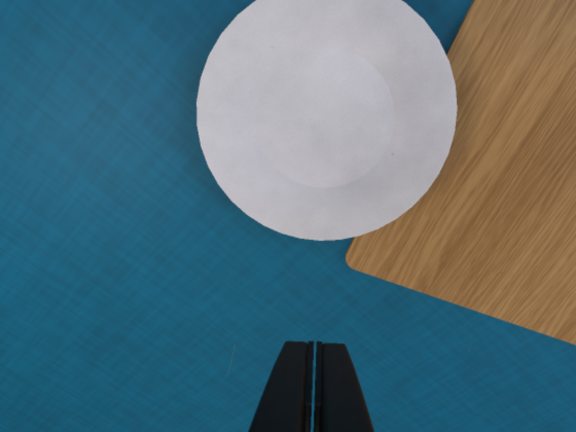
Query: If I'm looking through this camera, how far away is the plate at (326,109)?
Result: 9.9 in.
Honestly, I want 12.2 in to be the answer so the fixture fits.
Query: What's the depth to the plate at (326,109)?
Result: 9.9 in.
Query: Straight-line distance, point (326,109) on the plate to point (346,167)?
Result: 1.5 in.
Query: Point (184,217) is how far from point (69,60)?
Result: 4.7 in.
